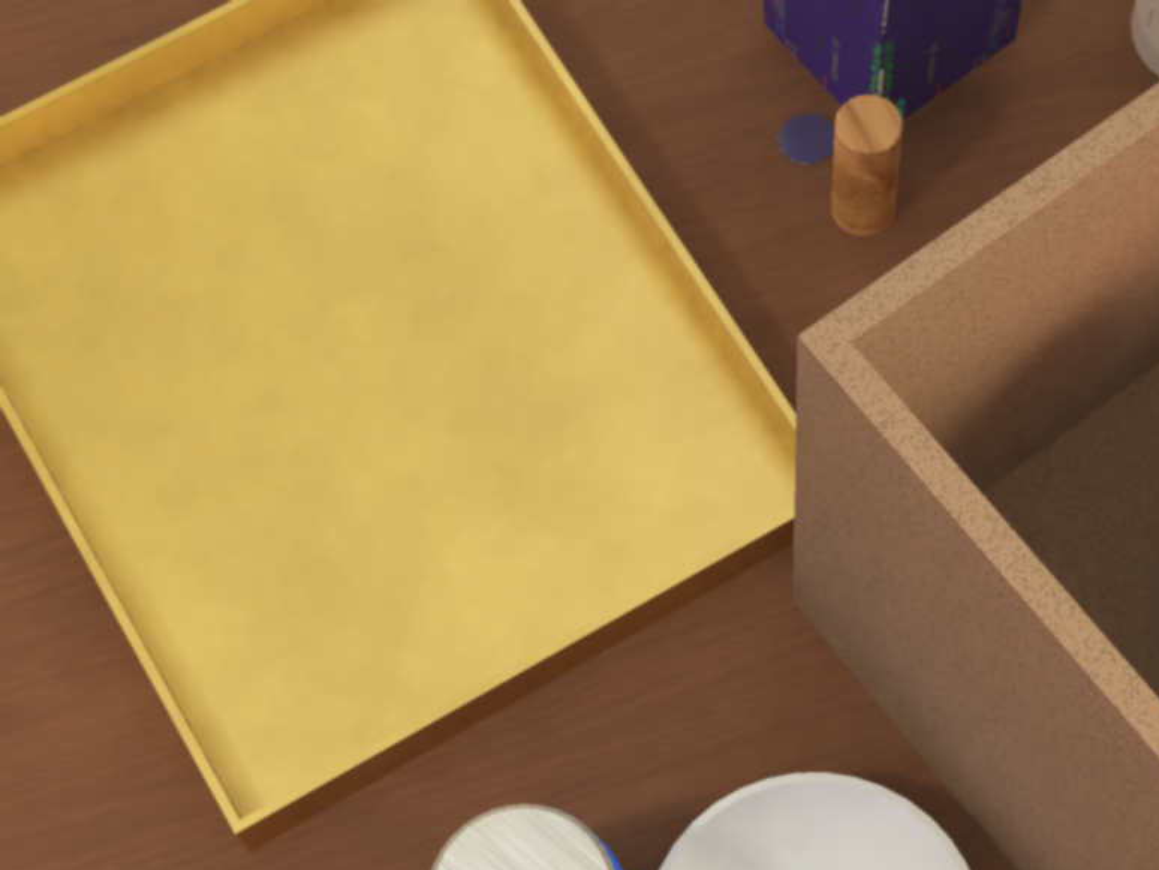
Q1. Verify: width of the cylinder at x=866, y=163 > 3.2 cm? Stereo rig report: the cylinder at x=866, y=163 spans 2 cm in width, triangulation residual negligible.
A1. No

